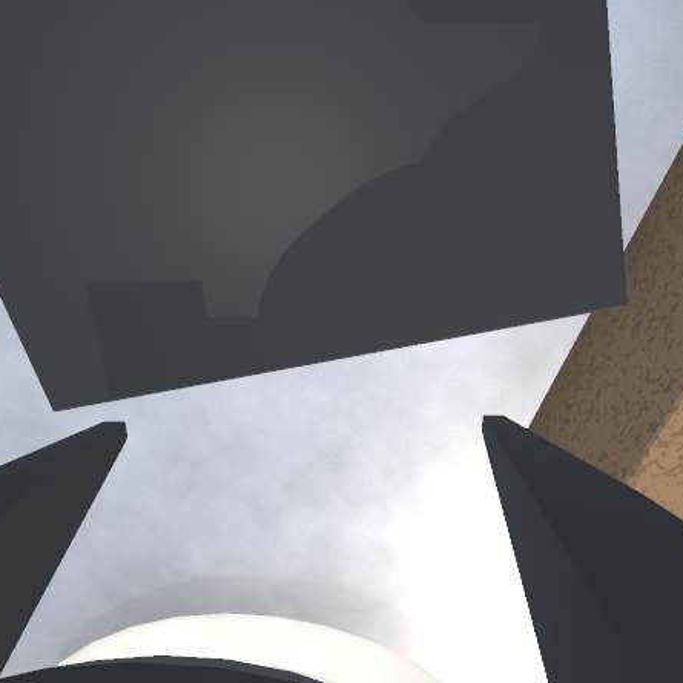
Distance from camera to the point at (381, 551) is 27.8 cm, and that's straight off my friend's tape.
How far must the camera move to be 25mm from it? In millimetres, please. 253mm
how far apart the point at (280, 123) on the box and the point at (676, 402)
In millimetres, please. 127mm
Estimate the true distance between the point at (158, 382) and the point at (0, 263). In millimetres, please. 46mm
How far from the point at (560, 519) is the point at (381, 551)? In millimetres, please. 205mm
